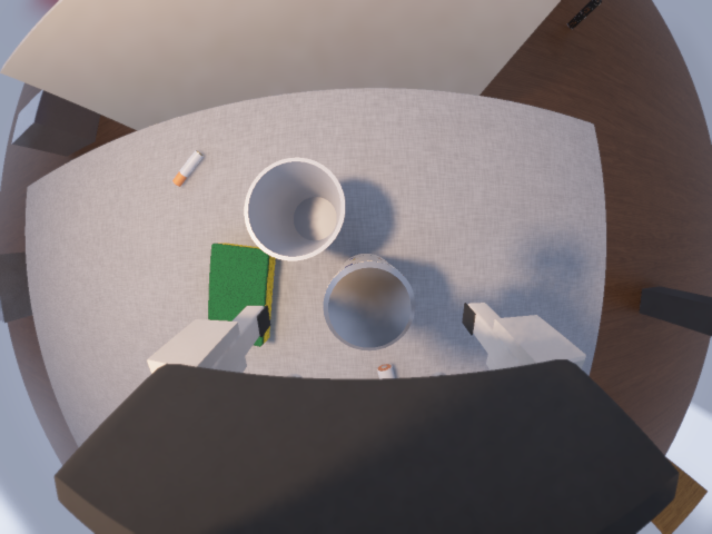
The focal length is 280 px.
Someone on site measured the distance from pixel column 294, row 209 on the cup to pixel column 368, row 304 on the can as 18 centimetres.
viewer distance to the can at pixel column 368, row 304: 21 centimetres.
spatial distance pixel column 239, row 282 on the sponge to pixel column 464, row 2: 70 centimetres.
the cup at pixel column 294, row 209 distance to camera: 34 centimetres.
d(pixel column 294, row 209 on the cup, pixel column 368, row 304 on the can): 18 centimetres.
